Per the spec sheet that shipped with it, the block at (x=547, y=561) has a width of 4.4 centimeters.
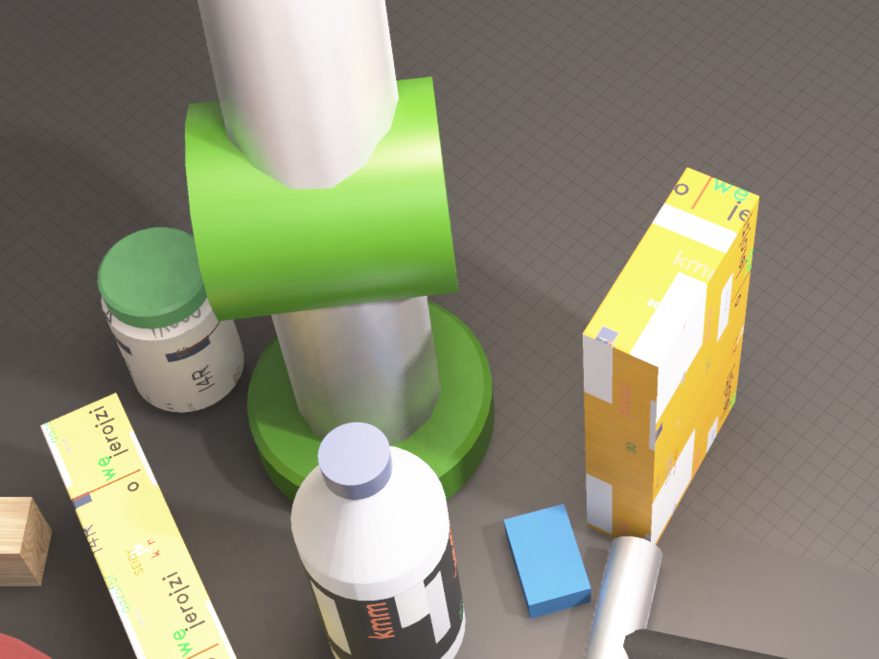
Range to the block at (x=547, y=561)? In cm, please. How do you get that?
Physical size ≈ 4.4 cm, as given
Endpoints: (515, 570), (578, 551)
Apparent size = √((578 - 515)² + (570 - 551)²) = 66 px
Focal length ≈ 1710 px
Depth = focal length · physical size / apparent size = 1710 · 4.4 / 66 = 114.0 cm
